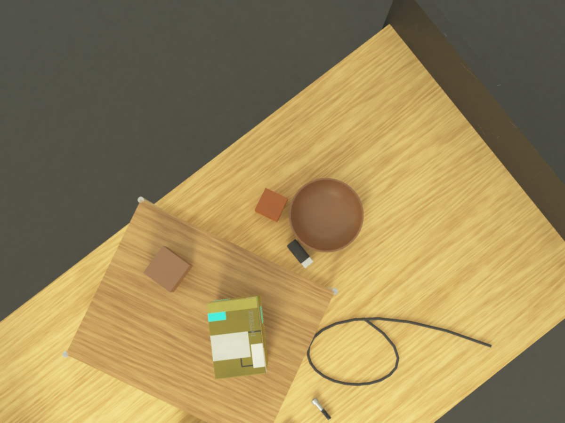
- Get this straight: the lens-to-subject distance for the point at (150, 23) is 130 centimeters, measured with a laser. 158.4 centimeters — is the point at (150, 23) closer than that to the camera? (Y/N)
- Y
